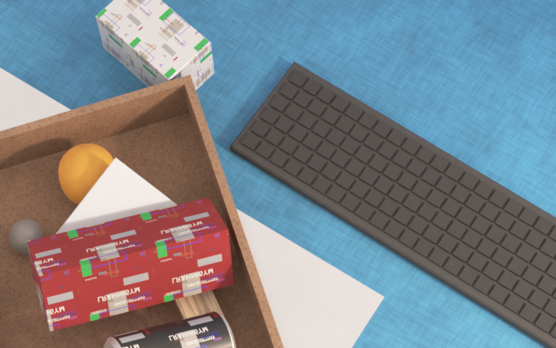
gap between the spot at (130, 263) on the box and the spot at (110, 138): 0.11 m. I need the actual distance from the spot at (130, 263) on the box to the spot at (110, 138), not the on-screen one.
0.11 m.
